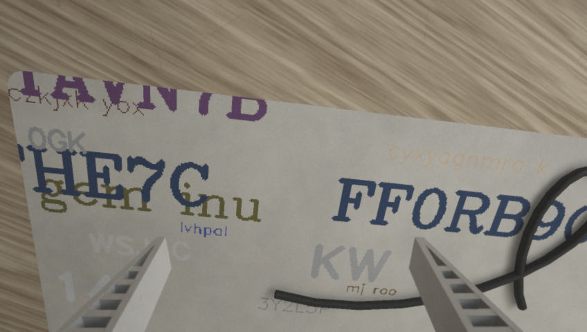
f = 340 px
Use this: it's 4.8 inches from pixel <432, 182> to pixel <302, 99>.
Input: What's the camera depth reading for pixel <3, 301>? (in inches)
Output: 11.7
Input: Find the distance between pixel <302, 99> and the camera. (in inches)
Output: 9.6
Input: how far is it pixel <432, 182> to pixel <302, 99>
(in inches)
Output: 4.8
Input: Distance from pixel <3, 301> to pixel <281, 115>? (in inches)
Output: 11.6
